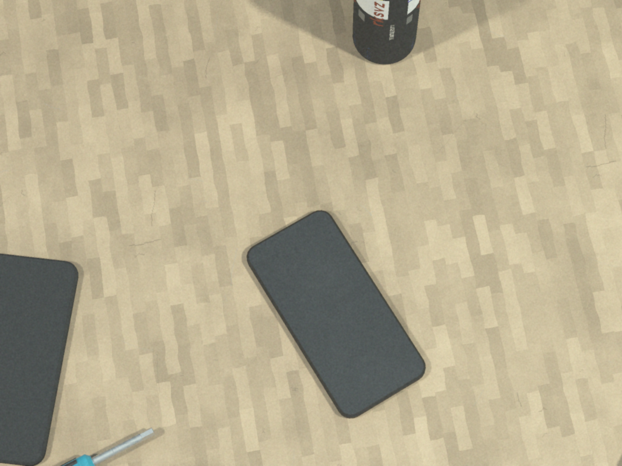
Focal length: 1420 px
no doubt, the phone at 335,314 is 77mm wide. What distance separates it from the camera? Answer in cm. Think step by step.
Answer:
Real span ≈ 7.7 cm (your figure)
Opposite edges: (294, 338), (377, 287)
Span in pixels = √((377 - 294)² + (338 - 287)²) = 97 px
Distance from the camera = focal length × real span / span in pixels = 1420 × 7.7 / 97 = 112.7 cm
